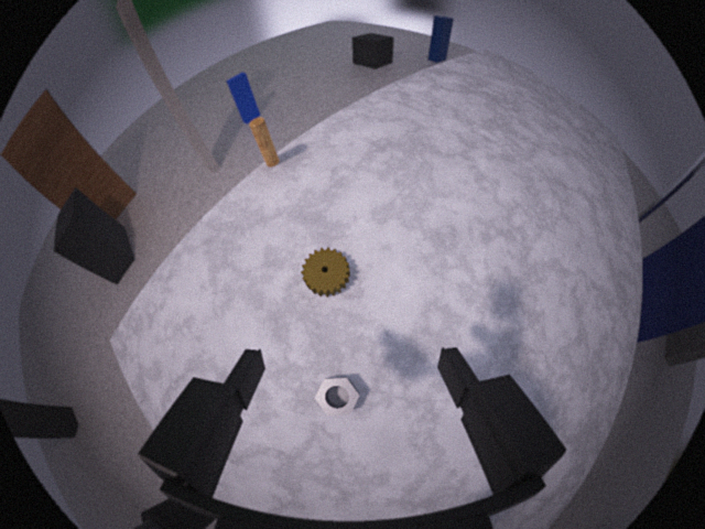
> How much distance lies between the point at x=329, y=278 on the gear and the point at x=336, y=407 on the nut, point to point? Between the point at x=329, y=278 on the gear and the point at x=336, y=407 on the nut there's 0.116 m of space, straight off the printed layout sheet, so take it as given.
0.116 m
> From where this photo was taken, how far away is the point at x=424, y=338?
0.206 m
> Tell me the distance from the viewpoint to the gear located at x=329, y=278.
0.216 m
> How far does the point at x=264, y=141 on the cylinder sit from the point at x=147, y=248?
1.256 m
